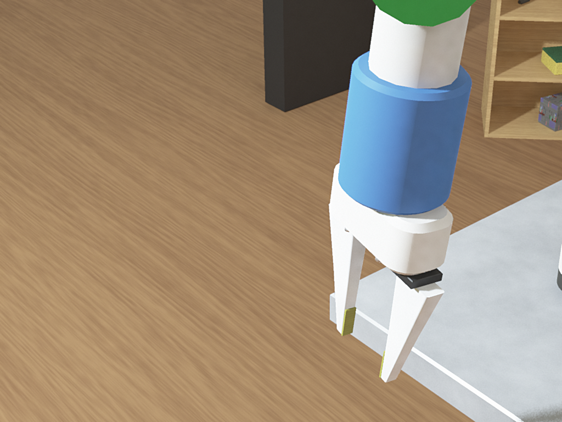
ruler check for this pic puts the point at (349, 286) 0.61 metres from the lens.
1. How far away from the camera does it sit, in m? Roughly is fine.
0.61 metres
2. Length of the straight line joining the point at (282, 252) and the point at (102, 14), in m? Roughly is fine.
~1.37 metres
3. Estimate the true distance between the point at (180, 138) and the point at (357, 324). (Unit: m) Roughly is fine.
~1.58 metres
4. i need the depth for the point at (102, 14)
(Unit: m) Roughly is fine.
~3.01 metres
